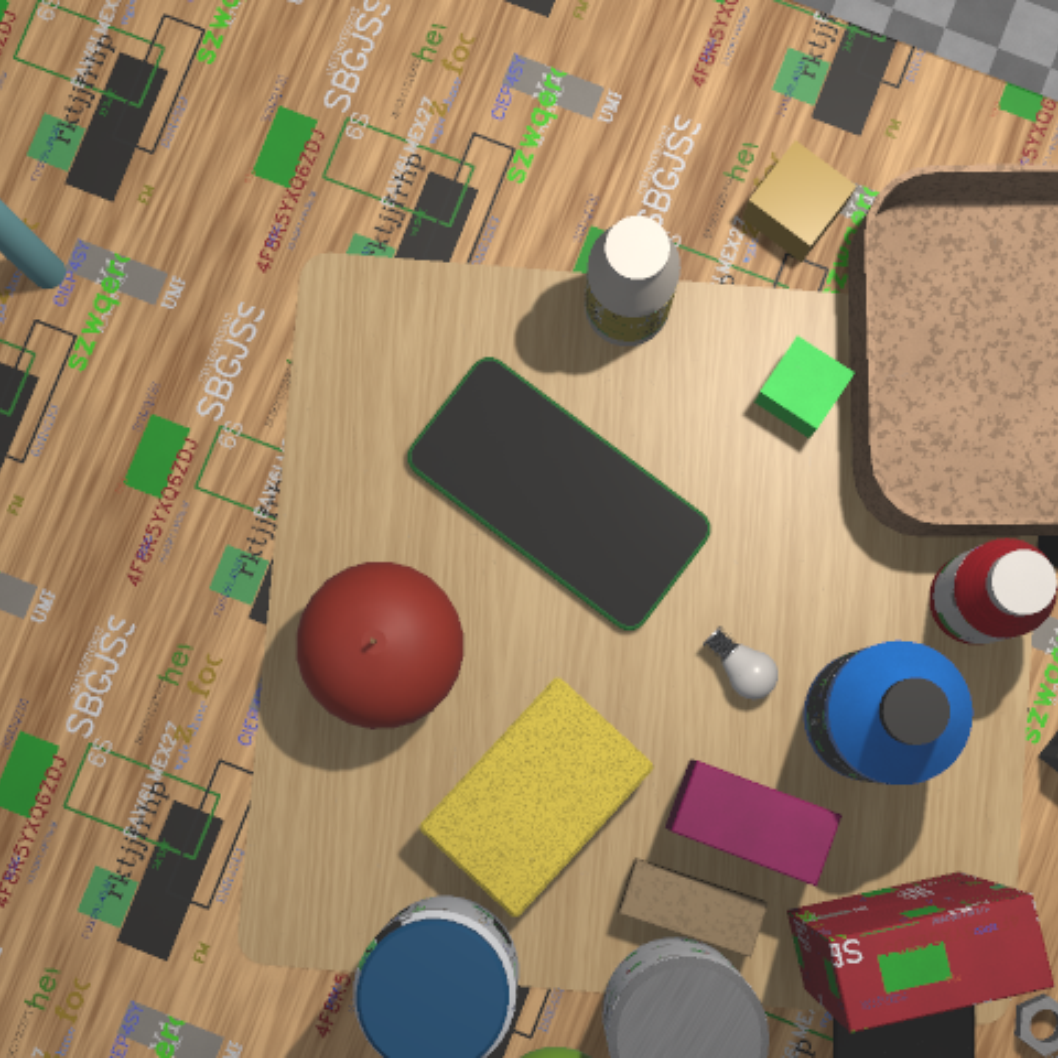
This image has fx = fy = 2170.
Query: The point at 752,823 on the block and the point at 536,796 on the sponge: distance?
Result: 11 centimetres.
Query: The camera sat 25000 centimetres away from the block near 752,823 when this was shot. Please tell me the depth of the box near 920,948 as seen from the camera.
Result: 94 centimetres.
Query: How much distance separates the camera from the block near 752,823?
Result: About 105 centimetres, going by the photo. Is 25000 centimetres a typo?
